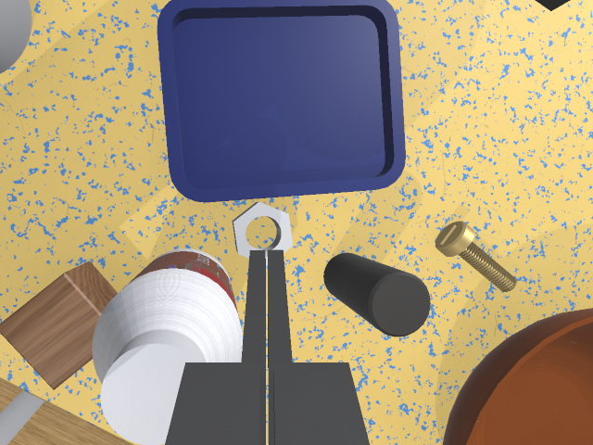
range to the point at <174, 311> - 133 mm
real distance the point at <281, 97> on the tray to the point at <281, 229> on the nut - 80 mm
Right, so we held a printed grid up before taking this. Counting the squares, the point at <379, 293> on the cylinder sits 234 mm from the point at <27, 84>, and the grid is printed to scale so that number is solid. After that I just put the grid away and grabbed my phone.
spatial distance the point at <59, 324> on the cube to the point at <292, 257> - 141 mm
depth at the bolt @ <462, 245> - 261 mm
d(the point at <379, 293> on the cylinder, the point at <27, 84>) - 234 mm
